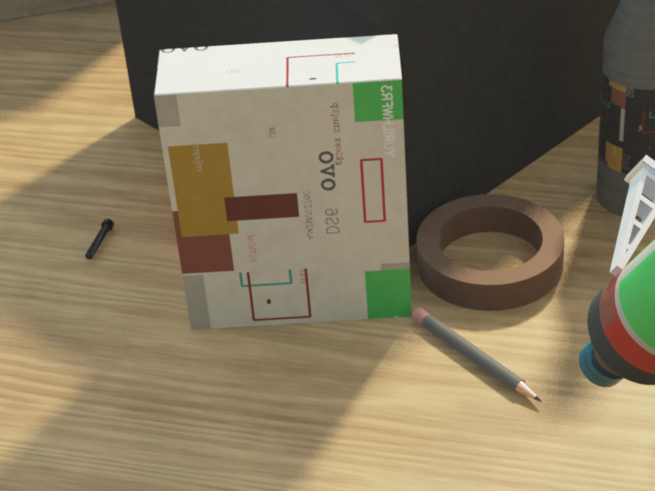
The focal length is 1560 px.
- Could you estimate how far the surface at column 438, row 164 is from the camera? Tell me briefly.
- Estimated at 1153 mm.
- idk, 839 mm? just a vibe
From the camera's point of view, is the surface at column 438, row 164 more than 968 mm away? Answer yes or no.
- Yes
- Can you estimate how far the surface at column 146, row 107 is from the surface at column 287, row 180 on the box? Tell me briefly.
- Around 316 mm, point to point.
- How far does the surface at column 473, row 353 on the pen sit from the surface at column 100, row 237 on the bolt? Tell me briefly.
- roughly 314 mm
